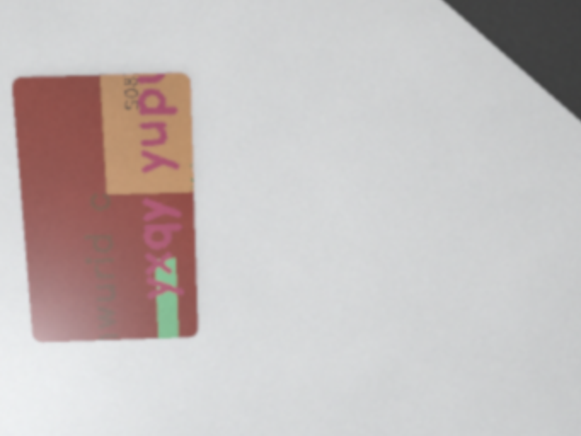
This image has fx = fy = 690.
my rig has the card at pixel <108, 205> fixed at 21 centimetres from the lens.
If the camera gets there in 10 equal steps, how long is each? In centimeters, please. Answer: 2.1 centimetres.
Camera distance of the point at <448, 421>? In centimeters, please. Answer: About 24.6 centimetres.
